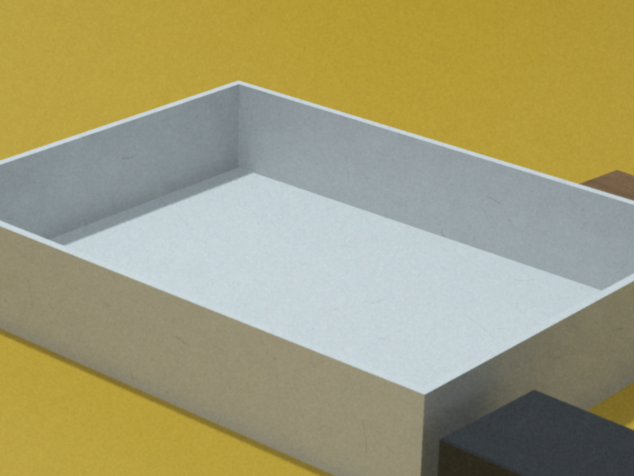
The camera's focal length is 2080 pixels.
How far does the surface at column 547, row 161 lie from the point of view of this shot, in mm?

1084 mm

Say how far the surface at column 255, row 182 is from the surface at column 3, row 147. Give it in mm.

141 mm

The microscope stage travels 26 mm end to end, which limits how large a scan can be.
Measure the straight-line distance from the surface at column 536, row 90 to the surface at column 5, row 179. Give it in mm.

374 mm

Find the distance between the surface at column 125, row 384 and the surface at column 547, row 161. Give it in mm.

330 mm

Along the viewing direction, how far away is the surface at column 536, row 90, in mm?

1190 mm

